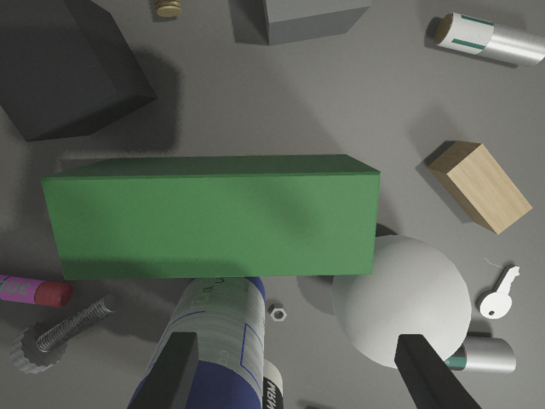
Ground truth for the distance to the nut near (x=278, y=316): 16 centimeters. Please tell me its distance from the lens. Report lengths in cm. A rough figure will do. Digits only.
16

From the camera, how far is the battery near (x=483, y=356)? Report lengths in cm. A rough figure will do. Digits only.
15

